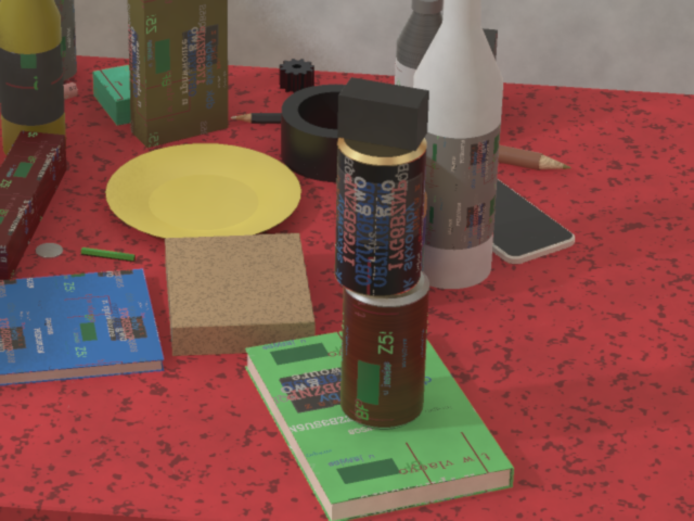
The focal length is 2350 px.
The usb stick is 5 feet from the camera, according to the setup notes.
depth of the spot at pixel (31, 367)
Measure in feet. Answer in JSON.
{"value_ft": 6.3}
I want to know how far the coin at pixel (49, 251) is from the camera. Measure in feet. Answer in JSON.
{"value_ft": 6.8}
